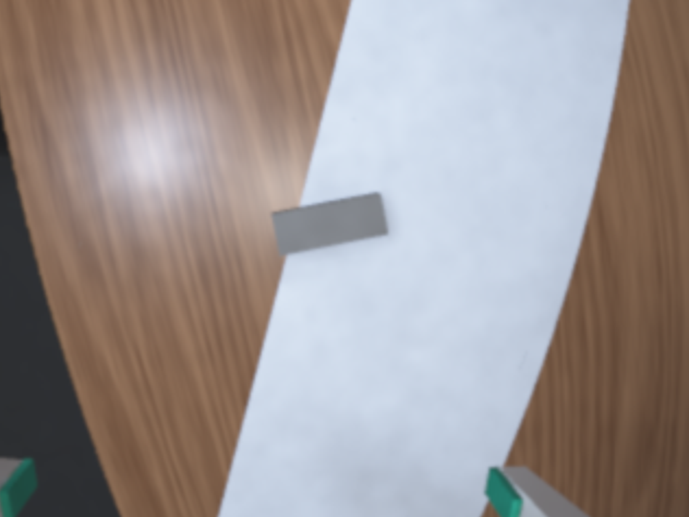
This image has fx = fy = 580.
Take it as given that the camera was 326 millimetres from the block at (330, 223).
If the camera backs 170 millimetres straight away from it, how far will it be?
496 millimetres
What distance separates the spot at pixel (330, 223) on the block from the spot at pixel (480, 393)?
154 millimetres
